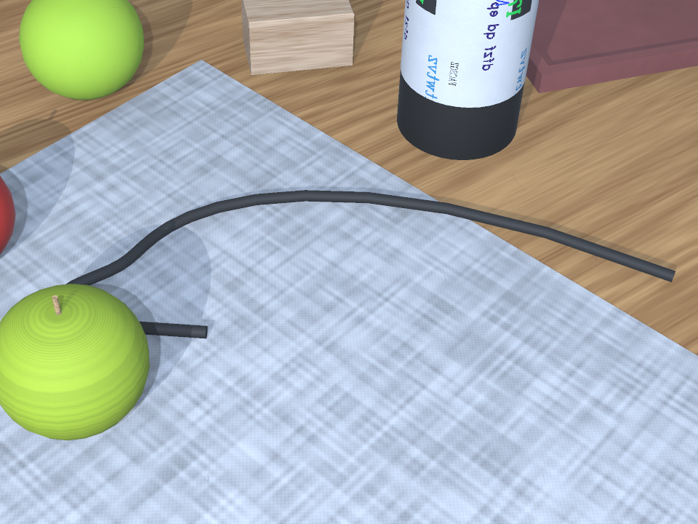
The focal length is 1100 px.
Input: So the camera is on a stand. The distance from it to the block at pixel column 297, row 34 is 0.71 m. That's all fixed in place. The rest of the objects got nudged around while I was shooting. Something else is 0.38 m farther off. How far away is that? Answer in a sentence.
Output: It works out to 1.09 m.
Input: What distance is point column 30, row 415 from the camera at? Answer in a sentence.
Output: The camera sees point column 30, row 415 at a depth of 0.48 m.
